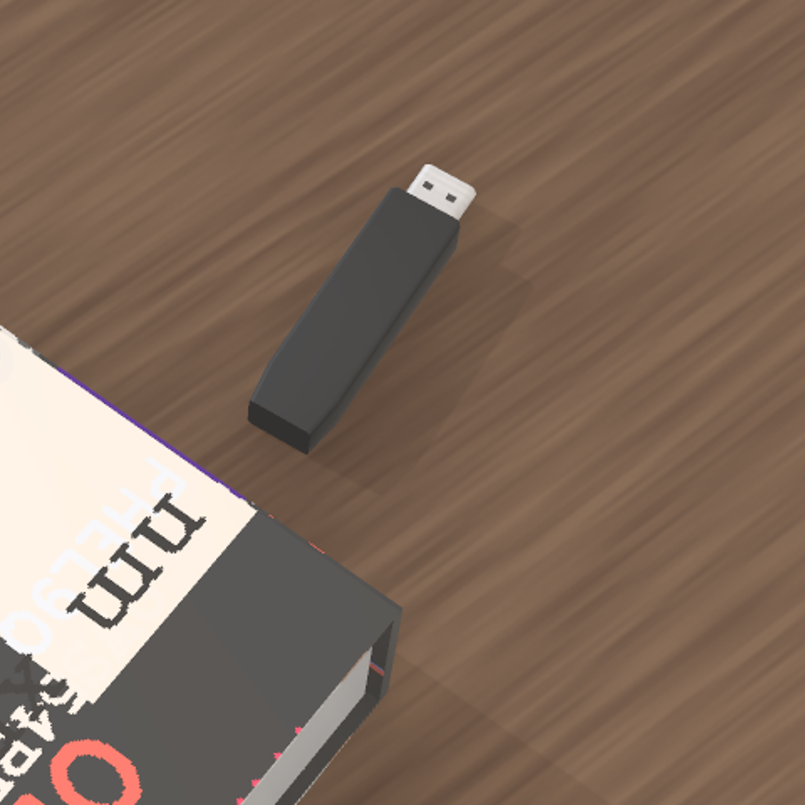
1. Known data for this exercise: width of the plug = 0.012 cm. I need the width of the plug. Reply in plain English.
I think there's been a mix-up: it looks like 0.012 m, not 0.012 cm.
